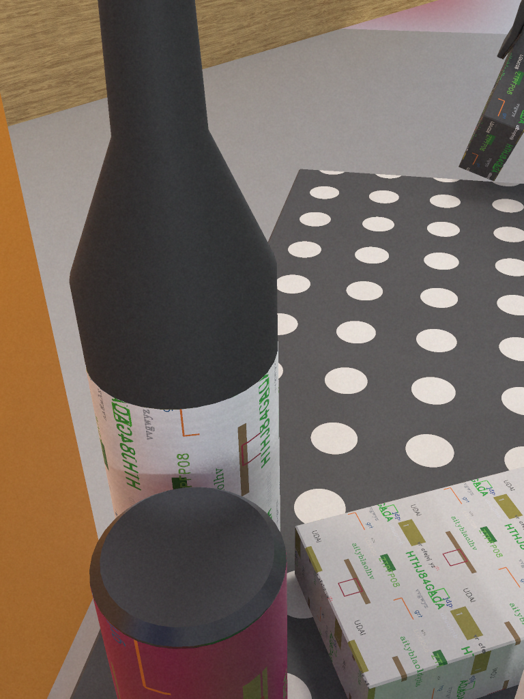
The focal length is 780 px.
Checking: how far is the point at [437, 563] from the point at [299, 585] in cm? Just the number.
7.4
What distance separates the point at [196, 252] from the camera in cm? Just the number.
25.3
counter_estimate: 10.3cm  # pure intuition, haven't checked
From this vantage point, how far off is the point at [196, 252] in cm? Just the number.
25.3
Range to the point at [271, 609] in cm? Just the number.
25
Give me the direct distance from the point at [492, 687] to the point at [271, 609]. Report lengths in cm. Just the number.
15.1
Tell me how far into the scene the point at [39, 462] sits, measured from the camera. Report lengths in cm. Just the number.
104.3
